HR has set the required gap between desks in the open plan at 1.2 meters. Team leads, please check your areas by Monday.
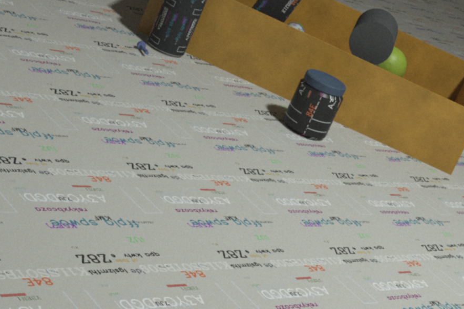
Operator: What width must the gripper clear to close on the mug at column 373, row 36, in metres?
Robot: 0.07 meters.
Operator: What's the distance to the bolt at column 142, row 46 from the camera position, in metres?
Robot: 1.84 meters.
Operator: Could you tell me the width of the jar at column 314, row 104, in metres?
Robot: 0.07 meters.
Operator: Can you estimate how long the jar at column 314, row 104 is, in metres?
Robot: 0.11 meters.
